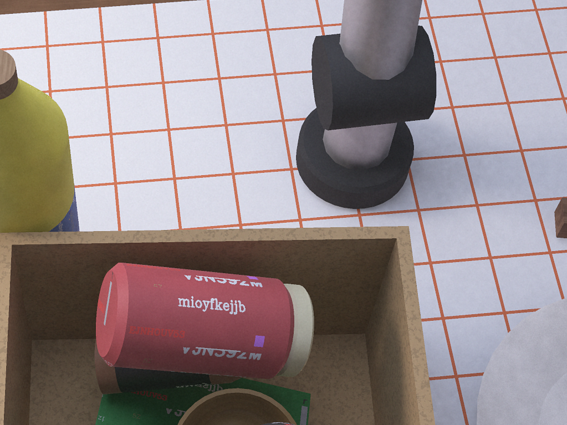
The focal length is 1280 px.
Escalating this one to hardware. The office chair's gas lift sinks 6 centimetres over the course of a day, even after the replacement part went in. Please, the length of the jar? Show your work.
Distance: about 90.0 cm
Edge pixels: (96, 312), (313, 332)
Size in pixels = sqrt((313 - 96)^2 + (332 - 312)^2) = 218 px
Actual size = distance * size in pixels / focal length = 90.0 * 218 / 1280 = 15.3 cm
